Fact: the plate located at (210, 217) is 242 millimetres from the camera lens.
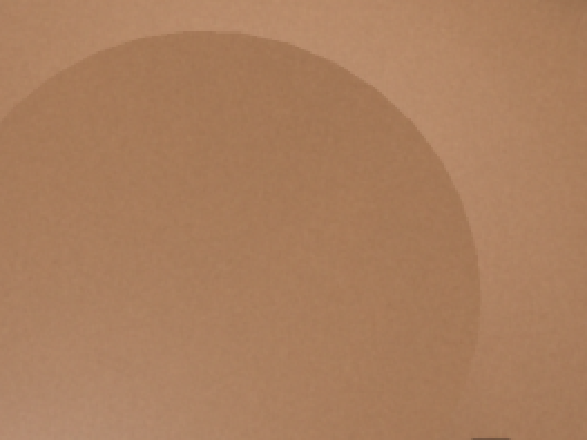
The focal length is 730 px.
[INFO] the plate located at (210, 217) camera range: 242 millimetres
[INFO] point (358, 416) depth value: 258 millimetres
